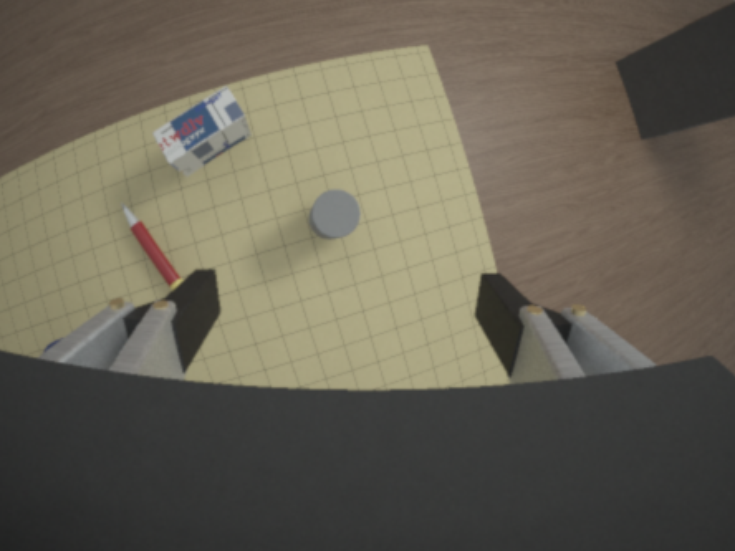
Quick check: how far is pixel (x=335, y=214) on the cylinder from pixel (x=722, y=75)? 169.3 cm
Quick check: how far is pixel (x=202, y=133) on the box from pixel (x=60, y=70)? 134 cm
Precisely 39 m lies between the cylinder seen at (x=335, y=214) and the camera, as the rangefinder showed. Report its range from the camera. I think there's been a mix-up: it looks like 38.6 cm, not 39 m.
